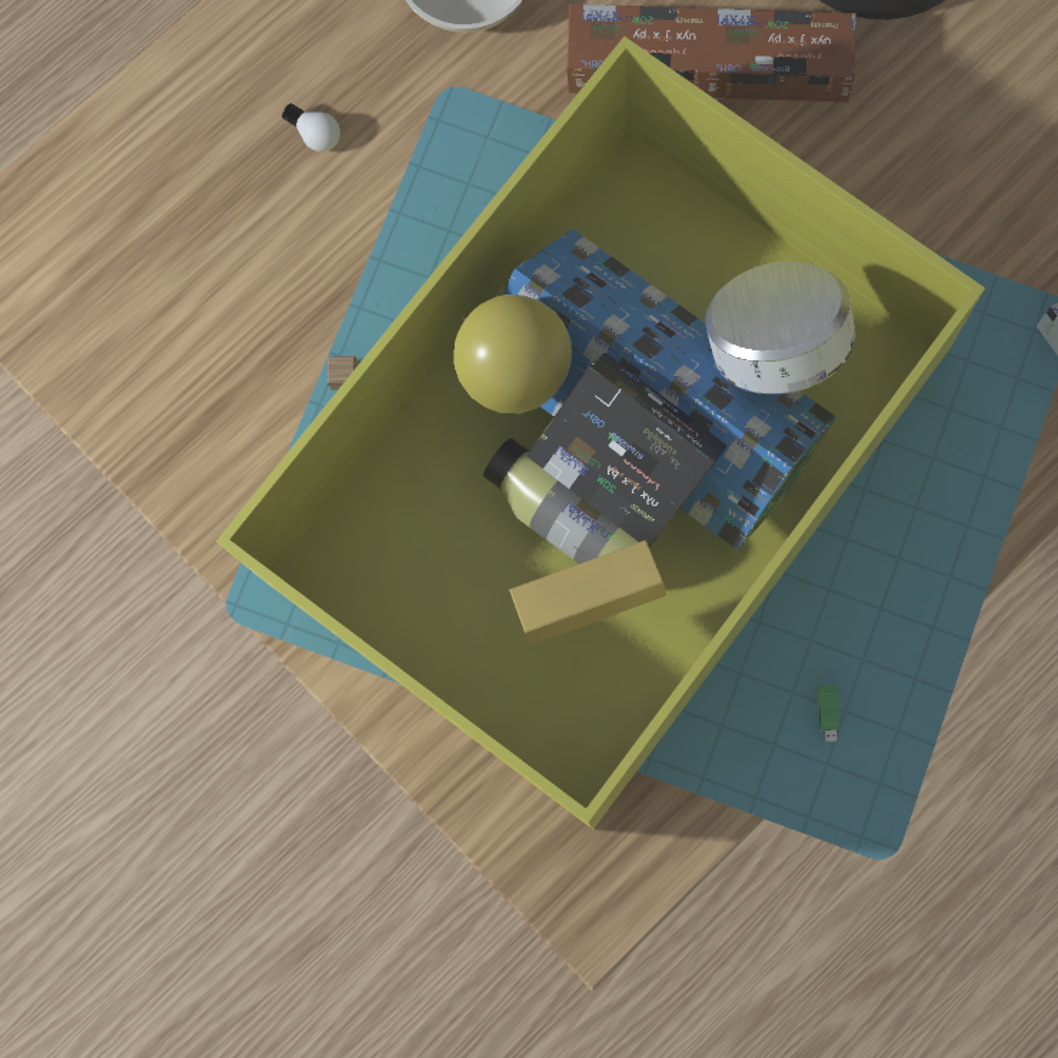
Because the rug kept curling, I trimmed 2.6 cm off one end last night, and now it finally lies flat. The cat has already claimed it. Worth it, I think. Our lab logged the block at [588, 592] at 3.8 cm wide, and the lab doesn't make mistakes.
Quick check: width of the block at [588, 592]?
According to the information above, 3.8 cm.

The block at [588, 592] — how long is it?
It's 9.4 cm long.

